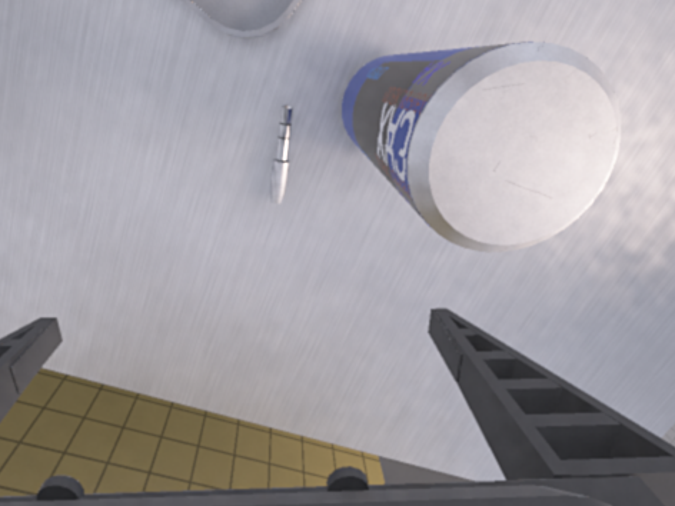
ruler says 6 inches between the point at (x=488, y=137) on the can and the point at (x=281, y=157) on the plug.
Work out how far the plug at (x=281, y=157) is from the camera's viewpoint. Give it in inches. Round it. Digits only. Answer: 9
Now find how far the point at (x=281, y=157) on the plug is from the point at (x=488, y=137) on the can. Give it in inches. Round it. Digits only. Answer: 6
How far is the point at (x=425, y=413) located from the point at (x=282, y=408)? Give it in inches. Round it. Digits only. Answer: 5
